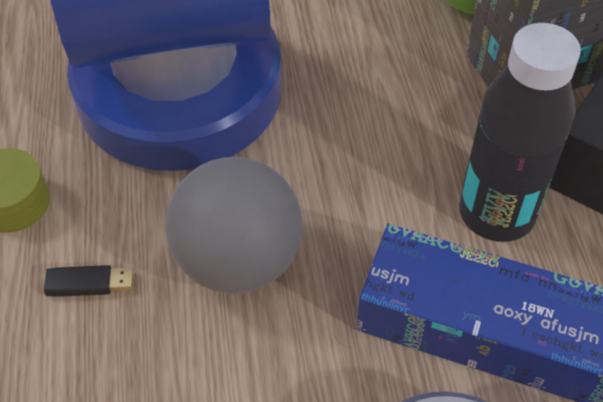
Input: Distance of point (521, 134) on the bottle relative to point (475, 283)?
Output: The 3D distance between point (521, 134) on the bottle and point (475, 283) comes to 7.7 centimetres.
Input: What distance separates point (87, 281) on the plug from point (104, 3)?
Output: A string stretched from point (87, 281) on the plug to point (104, 3) would measure 14.7 centimetres.
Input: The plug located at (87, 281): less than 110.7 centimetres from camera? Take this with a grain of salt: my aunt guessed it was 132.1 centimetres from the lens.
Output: Yes.
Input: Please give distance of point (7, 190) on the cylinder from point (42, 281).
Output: Straight-line distance, point (7, 190) on the cylinder to point (42, 281): 5.4 centimetres.
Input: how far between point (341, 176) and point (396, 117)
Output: Straight-line distance, point (341, 176) to point (396, 117): 5.7 centimetres.
